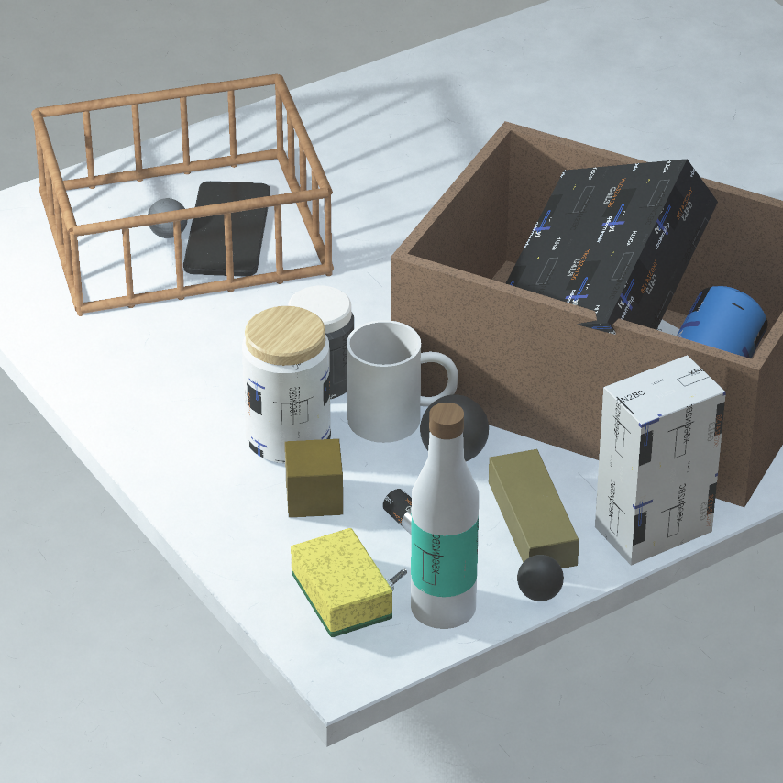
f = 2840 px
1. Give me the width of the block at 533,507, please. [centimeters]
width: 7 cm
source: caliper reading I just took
7 cm.
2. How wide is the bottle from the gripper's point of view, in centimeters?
8 cm.
